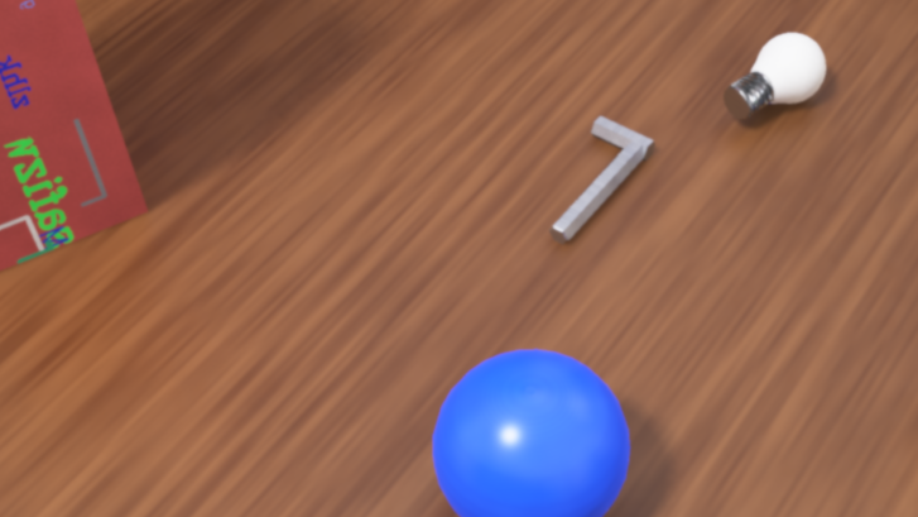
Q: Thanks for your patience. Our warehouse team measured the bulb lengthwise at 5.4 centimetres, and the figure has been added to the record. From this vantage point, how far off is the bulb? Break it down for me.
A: Actual size = 5.4 cm, as given
Edge pixels: (741, 118), (816, 43)
Apparent size = √((816 - 741)² + (118 - 43)²) = 106 px
Focal length ≈ 1320 px
Distance = focal length × actual size / apparent size = 1320 × 5.4 / 106 = 67.2 cm
